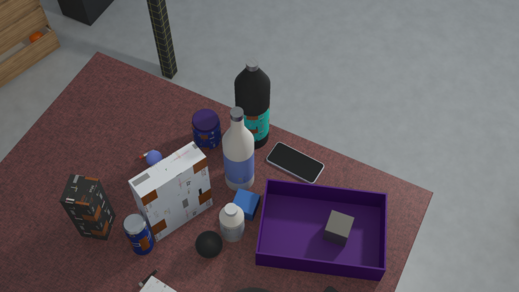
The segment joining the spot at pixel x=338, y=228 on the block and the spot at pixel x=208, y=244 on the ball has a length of 31 centimeters.
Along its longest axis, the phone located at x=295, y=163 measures 14 centimeters.
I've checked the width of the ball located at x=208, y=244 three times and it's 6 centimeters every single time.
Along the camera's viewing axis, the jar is 139 centimeters out.
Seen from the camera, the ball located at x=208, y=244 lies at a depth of 127 centimeters.
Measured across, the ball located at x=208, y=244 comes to 6 centimeters.
